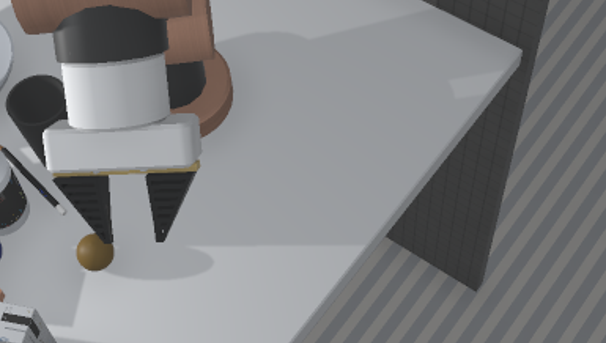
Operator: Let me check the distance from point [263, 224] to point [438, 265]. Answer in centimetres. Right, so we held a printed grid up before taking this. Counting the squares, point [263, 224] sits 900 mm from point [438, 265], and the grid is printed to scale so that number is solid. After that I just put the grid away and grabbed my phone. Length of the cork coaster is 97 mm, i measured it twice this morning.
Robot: 90cm
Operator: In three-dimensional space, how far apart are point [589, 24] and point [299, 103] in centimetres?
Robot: 130.1cm
